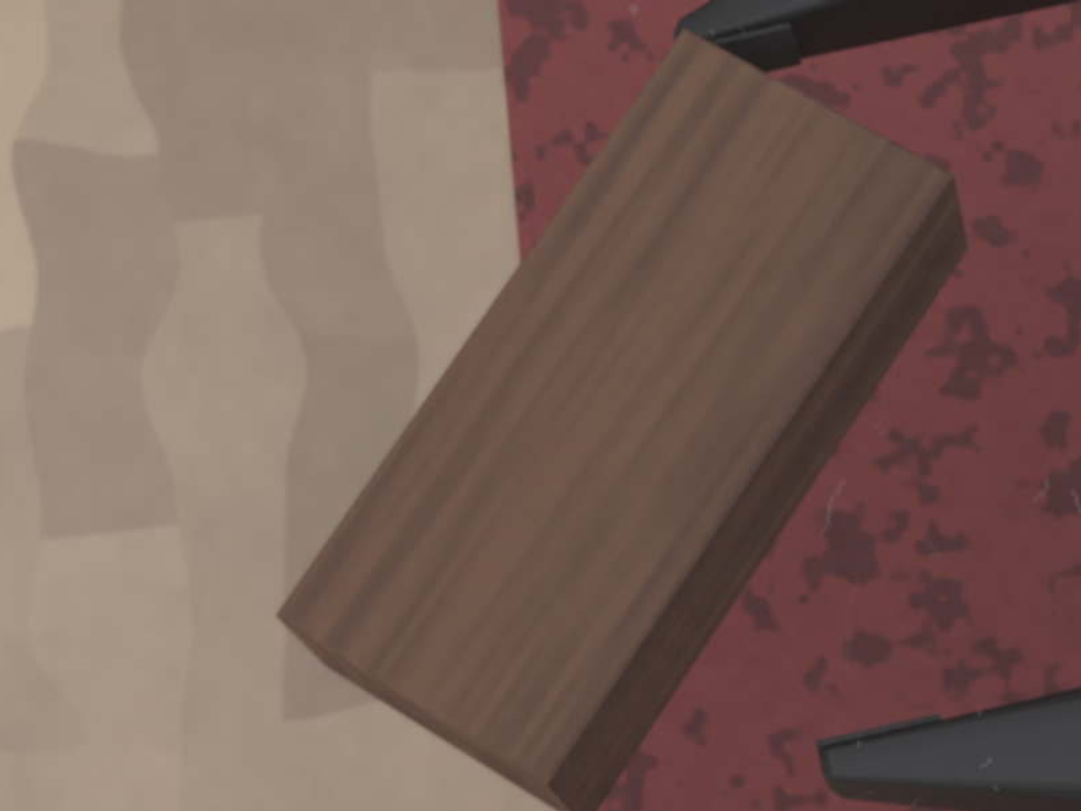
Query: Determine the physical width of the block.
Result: 44 millimetres
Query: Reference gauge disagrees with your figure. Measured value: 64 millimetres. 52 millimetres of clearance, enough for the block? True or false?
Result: false
